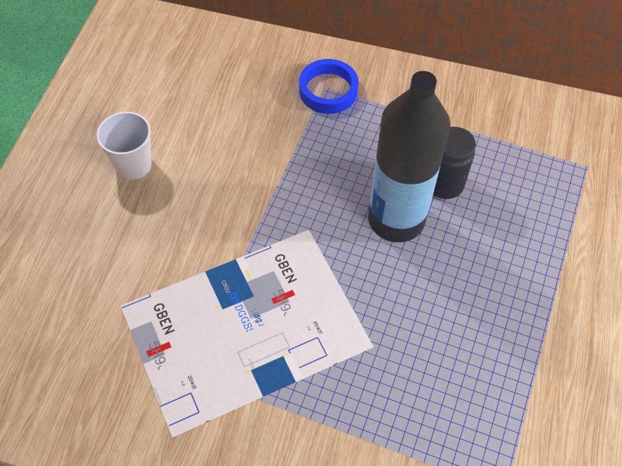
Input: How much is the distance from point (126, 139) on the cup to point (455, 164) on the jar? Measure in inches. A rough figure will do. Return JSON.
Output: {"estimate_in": 20}
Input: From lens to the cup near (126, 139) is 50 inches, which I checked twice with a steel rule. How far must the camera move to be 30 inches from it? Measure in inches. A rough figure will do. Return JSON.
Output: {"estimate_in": 20}
